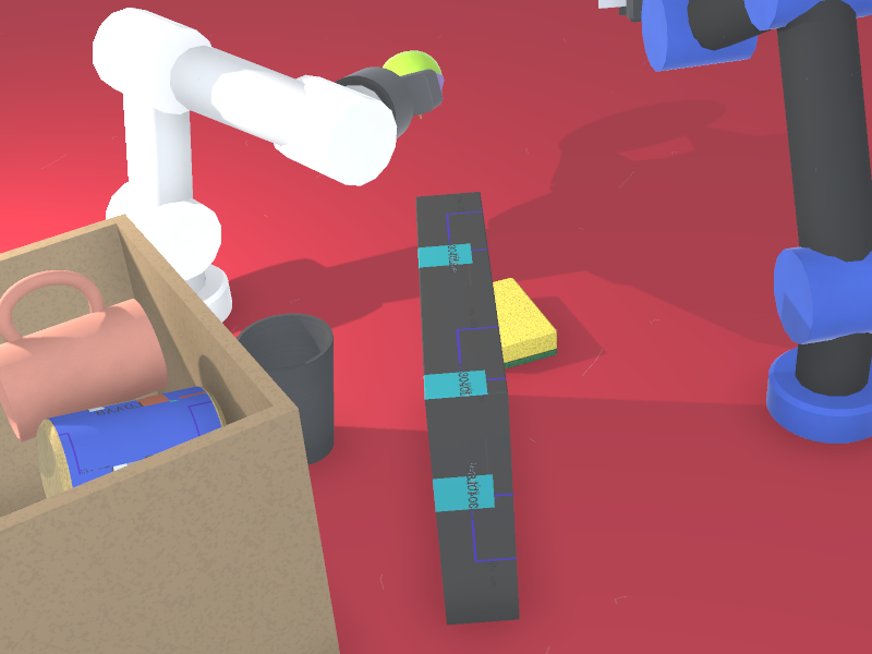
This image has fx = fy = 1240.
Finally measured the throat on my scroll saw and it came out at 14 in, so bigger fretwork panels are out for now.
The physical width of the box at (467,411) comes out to 2 in.
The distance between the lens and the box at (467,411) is 30 in.
